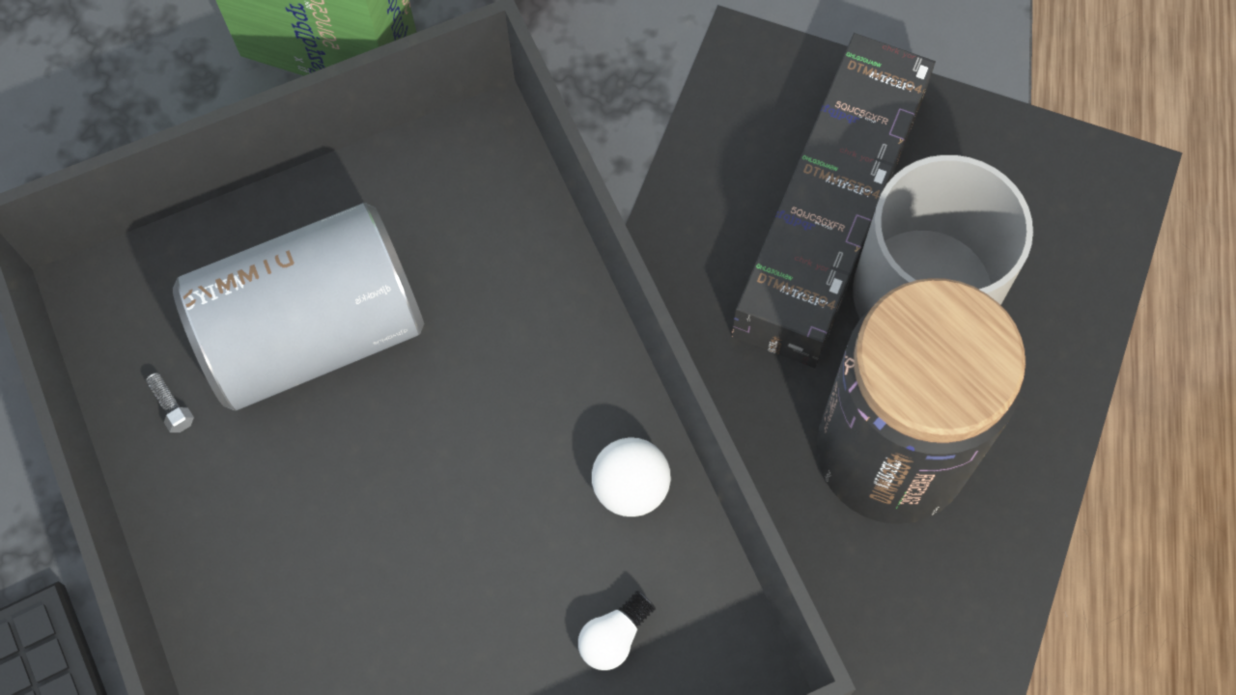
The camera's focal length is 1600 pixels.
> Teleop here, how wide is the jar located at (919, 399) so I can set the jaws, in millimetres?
approx. 76 mm
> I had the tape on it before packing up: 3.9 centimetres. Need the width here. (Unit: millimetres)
39 mm
